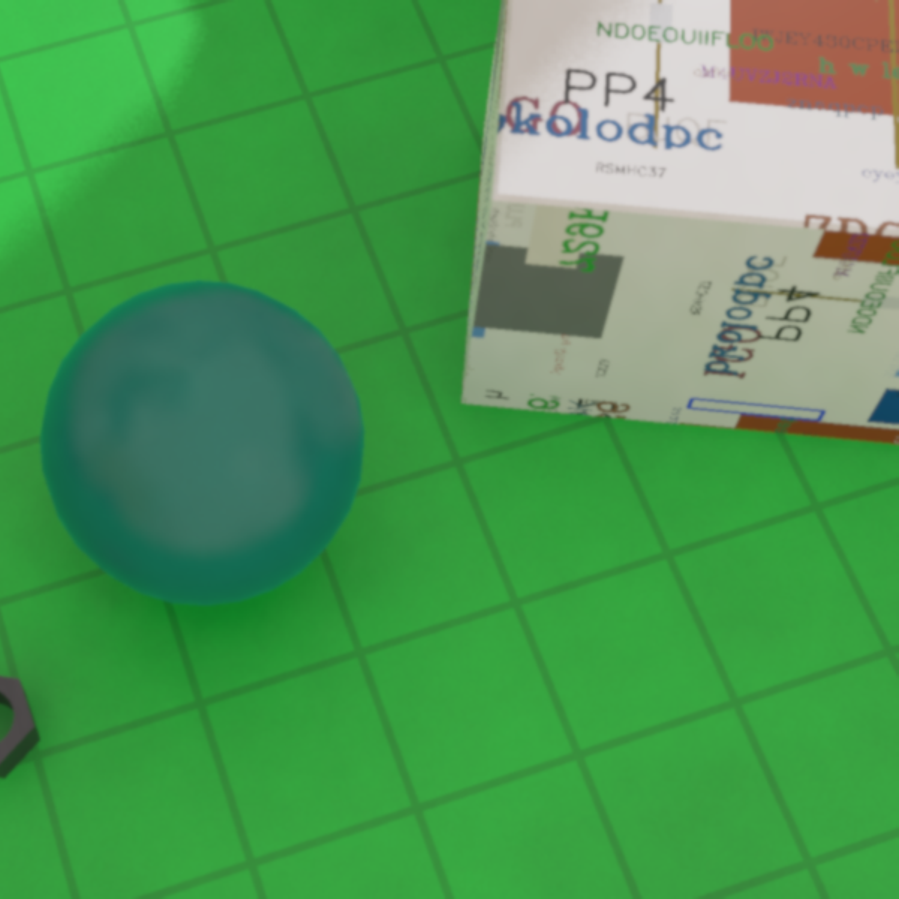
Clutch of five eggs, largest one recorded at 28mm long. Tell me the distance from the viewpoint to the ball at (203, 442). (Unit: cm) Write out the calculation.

Physical span ≈ 5.5 cm
Endpoints: (49, 493), (355, 391)
Apparent span = √((355 - 49)² + (493 - 391)²) = 323 px
Focal length ≈ 1810 px
Depth = focal length × physical span / apparent span = 1810 × 5.5 / 323 = 30.8 cm
